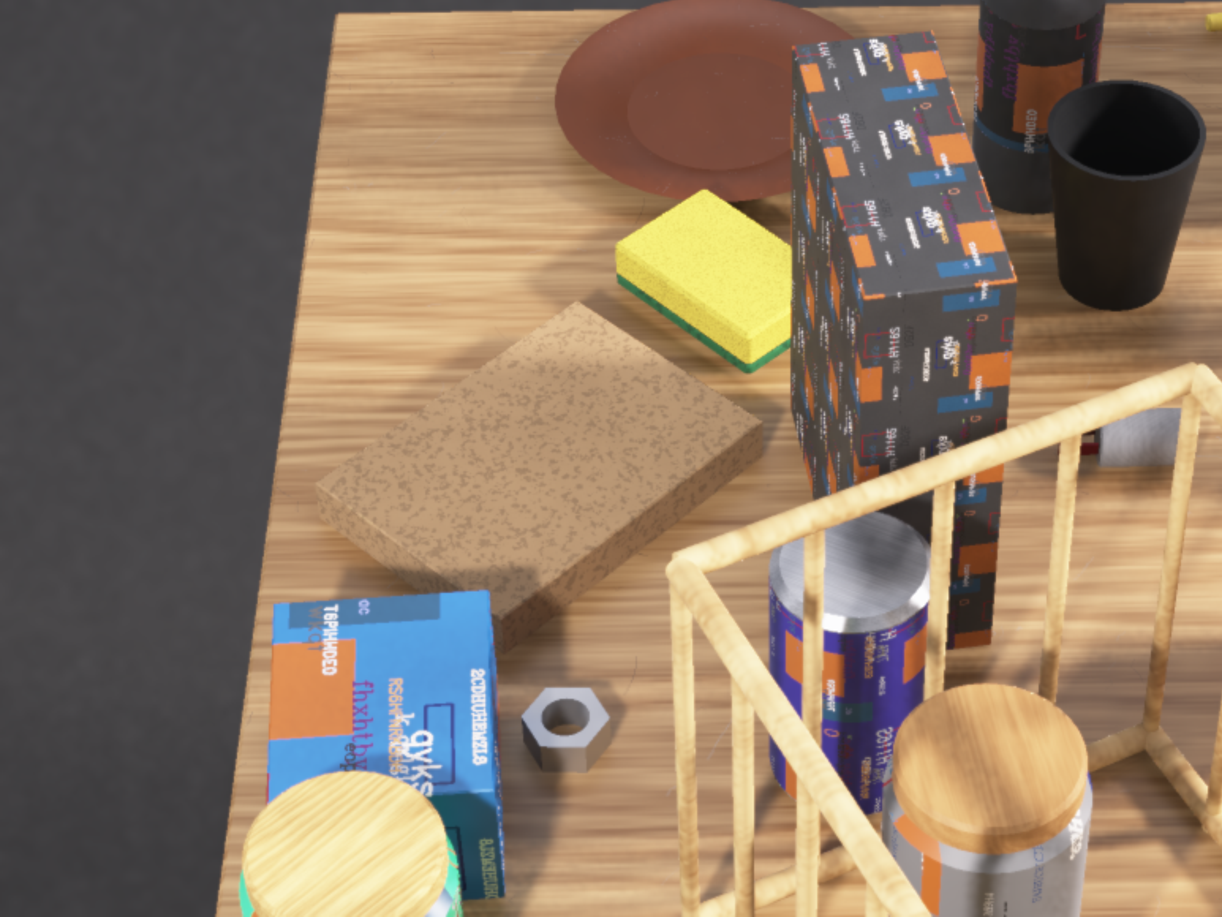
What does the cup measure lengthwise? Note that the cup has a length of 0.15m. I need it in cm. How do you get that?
True size = 15.0 cm (your figure)
So the length is 15.0 cm.
